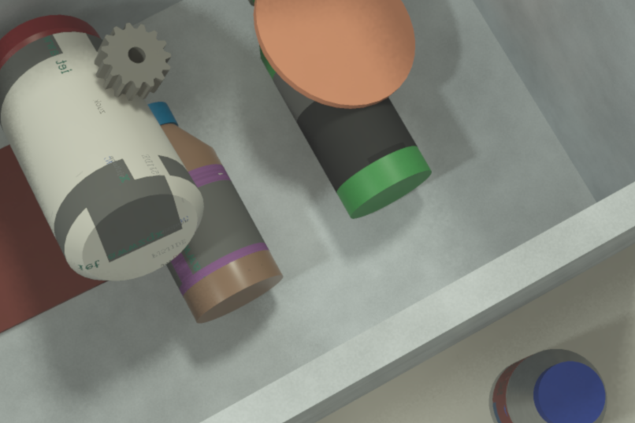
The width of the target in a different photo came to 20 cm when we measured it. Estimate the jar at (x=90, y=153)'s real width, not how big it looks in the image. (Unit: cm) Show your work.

Distance: about 52.4 cm
Edges: (27, 177), (153, 114)
Span in pixels = sqrt((153 - 27)^2 + (177 - 114)^2) = 141 px
Focal length: about 1110 px
Real span = distance * span in pixels / focal length = 52.4 * 141 / 1110 = 6.7 cm
